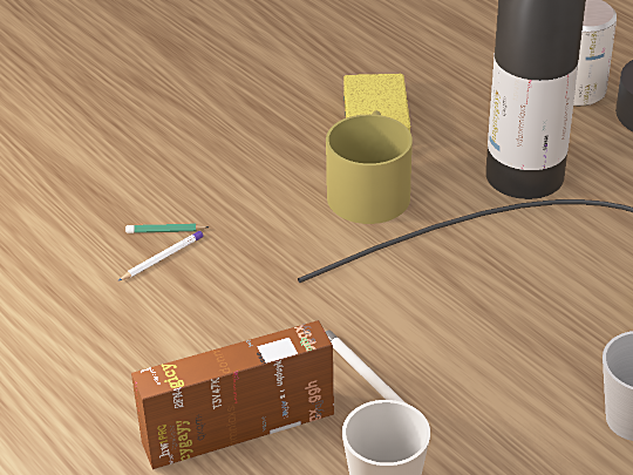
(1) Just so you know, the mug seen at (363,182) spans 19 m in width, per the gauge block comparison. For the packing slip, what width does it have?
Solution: That 19 m doesn't fit this picture. I'd estimate 0.09 m.
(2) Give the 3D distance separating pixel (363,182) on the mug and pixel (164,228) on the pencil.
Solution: 0.22 m.
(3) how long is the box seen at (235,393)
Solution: 0.18 m.
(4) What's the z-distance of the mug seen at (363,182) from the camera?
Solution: 1.5 m.
